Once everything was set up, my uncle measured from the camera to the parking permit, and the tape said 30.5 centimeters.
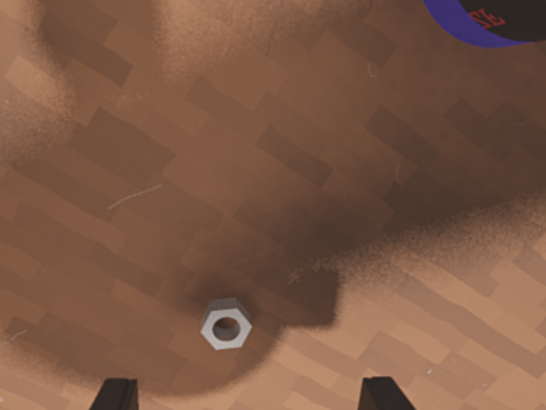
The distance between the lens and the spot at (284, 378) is 15.8 centimeters.
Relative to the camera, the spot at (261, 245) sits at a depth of 14.1 centimeters.
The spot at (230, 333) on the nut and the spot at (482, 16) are 12.6 centimeters apart.
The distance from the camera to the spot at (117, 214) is 13 centimeters.
